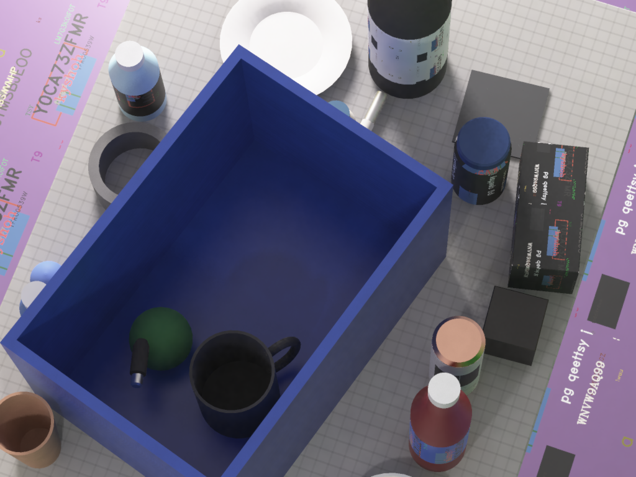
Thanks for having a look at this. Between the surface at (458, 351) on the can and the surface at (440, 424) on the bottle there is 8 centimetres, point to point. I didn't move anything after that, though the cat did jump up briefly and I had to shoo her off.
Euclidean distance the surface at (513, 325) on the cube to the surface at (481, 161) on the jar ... 15 centimetres
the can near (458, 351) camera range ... 167 centimetres
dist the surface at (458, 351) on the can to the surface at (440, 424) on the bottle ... 8 centimetres
